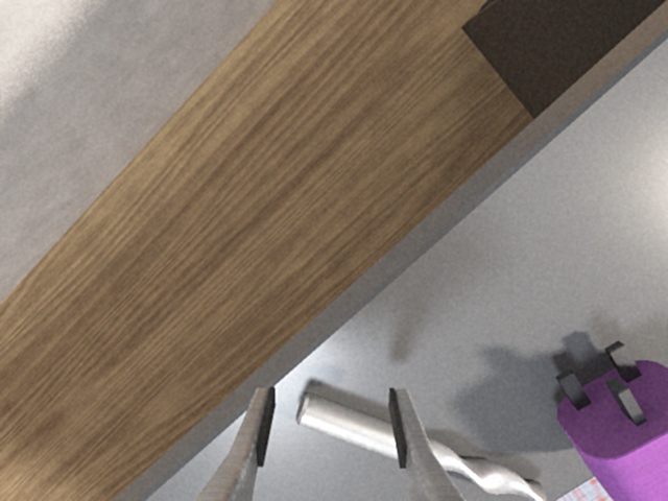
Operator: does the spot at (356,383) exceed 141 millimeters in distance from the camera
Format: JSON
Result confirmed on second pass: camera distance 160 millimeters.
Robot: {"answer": true}
